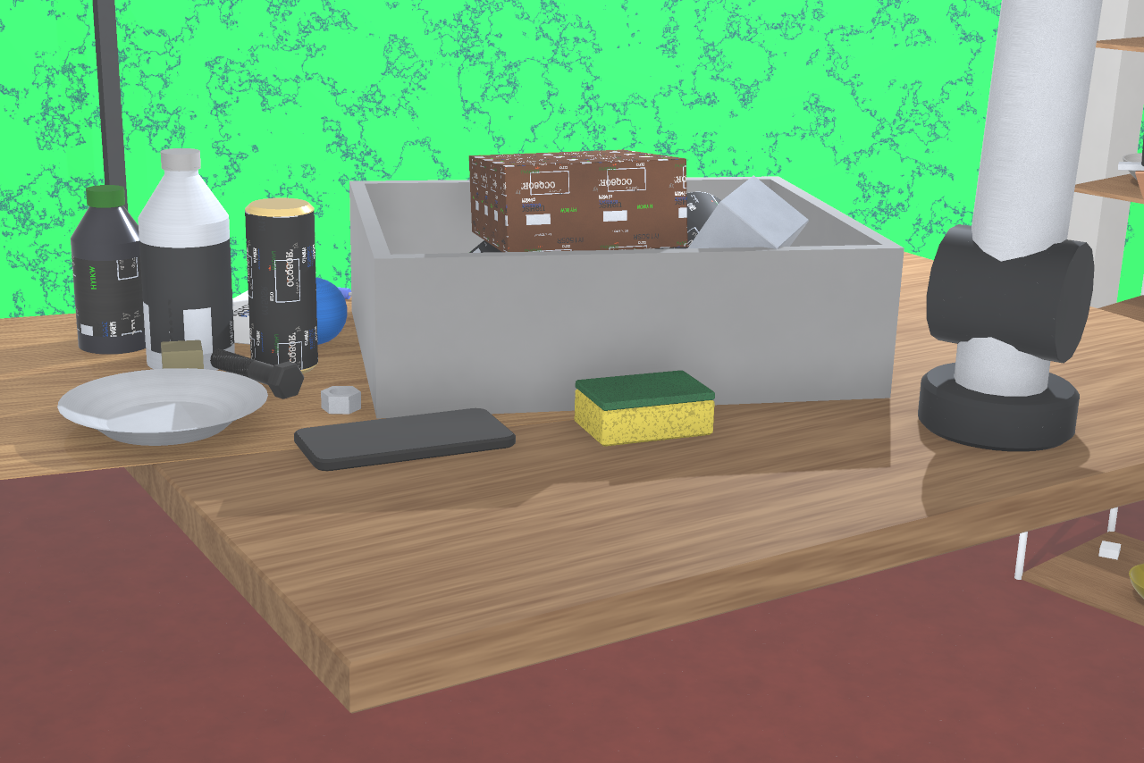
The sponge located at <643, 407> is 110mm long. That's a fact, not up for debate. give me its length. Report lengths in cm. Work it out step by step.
Real size ~ 11.0 cm (given)
So the length is 11.0 cm.
